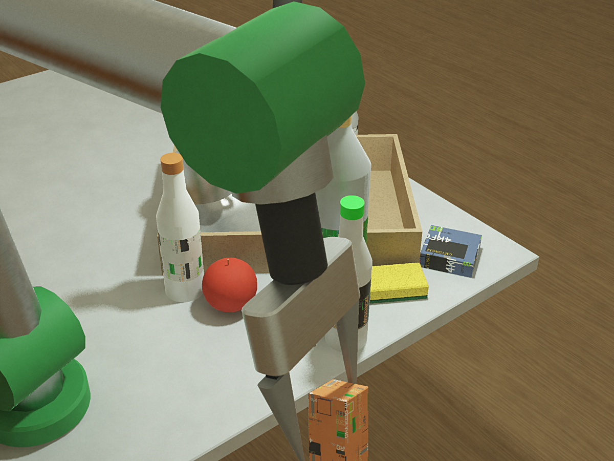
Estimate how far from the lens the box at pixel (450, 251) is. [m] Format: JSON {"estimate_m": 1.28}
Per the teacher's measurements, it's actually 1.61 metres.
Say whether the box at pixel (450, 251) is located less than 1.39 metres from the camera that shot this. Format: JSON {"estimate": false}
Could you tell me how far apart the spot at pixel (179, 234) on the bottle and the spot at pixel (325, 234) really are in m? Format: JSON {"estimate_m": 0.26}
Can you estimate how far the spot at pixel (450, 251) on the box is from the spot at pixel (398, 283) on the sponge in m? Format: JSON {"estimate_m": 0.15}
